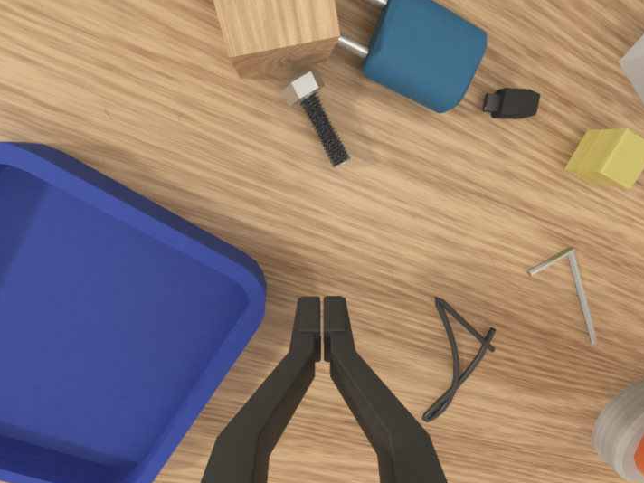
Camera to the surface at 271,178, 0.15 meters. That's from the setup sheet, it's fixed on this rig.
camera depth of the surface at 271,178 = 0.15 meters.
